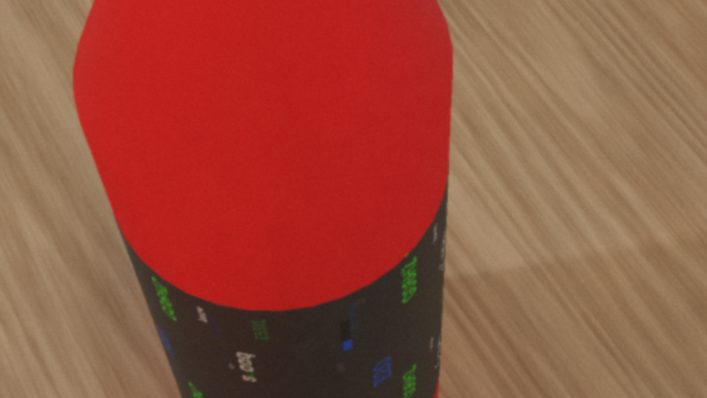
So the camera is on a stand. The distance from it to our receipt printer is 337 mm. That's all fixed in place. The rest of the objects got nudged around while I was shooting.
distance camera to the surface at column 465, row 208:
458 mm
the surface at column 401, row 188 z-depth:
254 mm
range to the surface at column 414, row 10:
244 mm
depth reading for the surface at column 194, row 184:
240 mm
